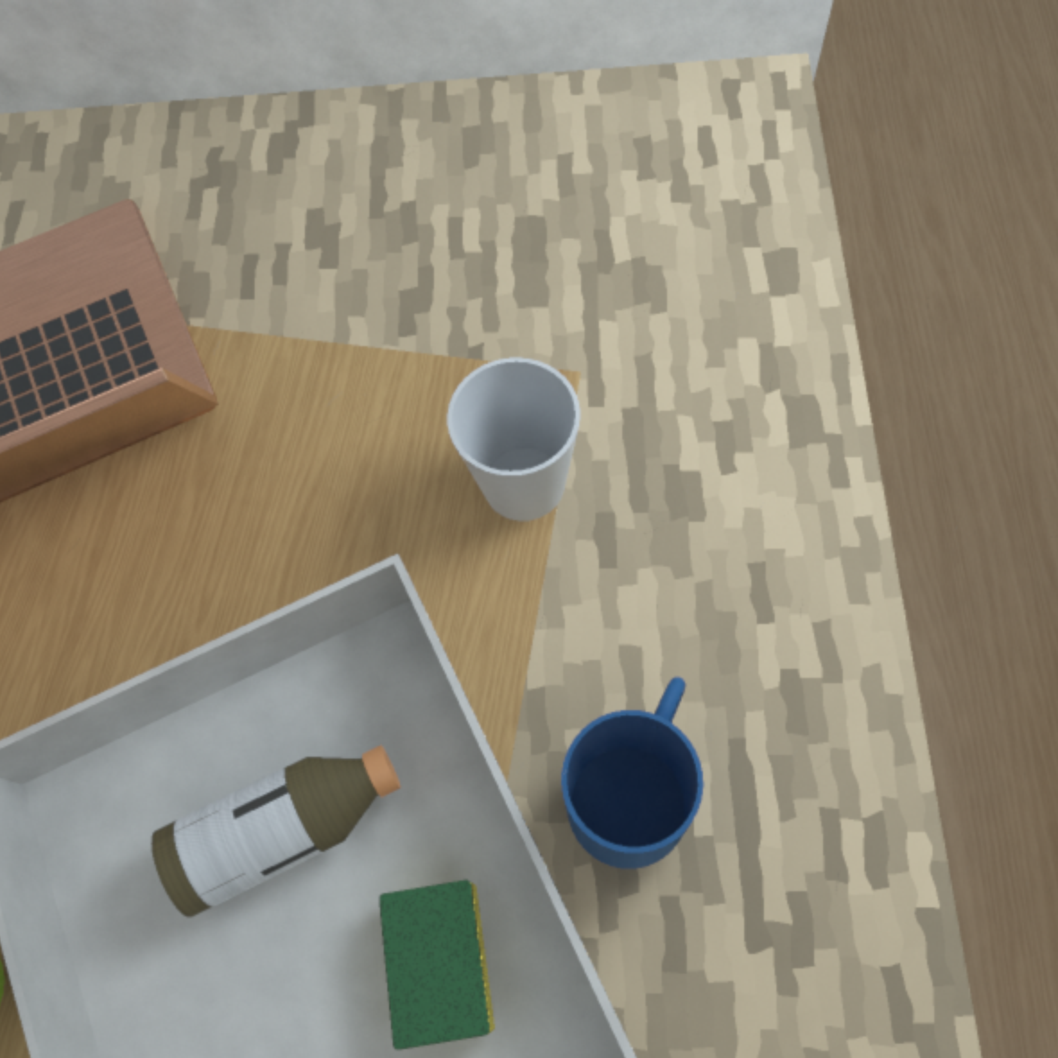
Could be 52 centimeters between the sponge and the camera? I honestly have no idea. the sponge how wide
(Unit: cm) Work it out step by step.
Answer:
Depth ≈ 61.9 cm
Edges: (387, 970), (485, 958)
Size in the image = √((485 − 387)² + (970 − 958)²) = 99 px
Focal length ≈ 1060 px
Actual size = depth × size in the image / focal length = 61.9 × 99 / 1060 = 5.8 cm
